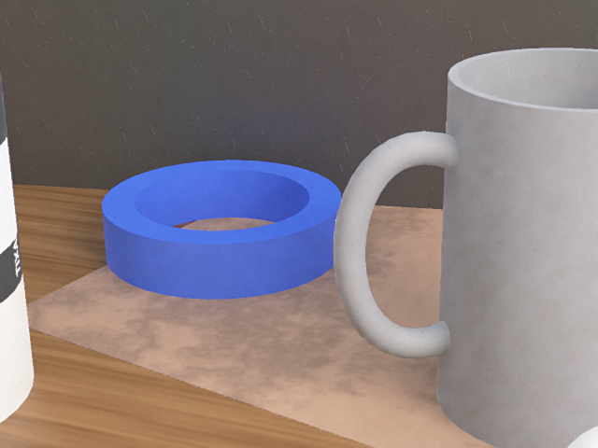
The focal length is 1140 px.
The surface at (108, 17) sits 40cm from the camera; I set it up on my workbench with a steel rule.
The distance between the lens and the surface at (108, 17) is 40cm.
